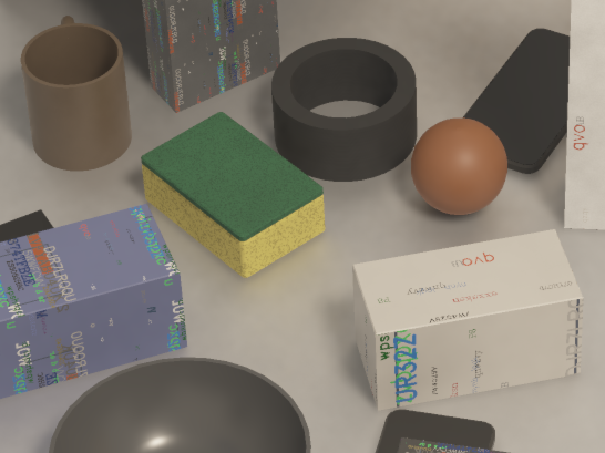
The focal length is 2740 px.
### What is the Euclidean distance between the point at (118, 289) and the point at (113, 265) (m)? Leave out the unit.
0.02

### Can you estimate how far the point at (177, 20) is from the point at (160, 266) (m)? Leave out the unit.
0.24

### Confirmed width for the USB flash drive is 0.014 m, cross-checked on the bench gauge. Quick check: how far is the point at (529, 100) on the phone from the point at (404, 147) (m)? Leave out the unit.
0.1

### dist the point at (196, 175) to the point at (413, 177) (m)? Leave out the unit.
0.15

